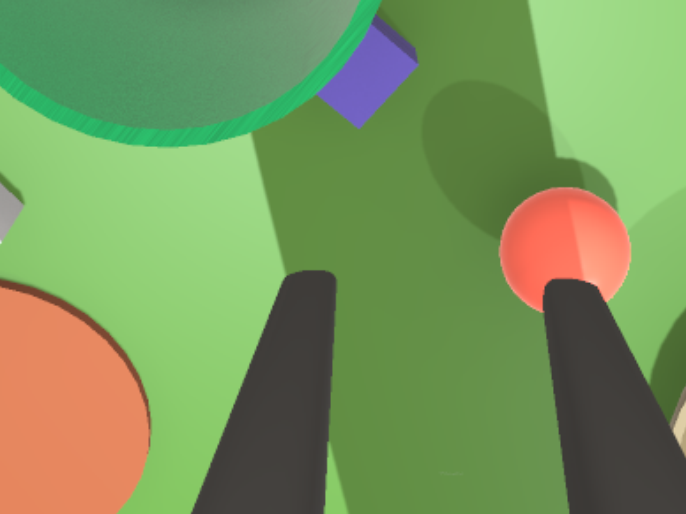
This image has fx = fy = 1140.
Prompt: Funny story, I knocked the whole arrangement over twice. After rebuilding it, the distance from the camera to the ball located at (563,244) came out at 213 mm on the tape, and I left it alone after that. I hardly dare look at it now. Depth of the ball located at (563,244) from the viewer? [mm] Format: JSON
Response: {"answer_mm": 213}

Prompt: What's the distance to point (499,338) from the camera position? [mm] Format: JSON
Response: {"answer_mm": 249}

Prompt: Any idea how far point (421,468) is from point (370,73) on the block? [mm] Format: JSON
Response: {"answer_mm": 100}

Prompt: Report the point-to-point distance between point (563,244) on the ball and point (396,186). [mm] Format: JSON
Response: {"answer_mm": 38}

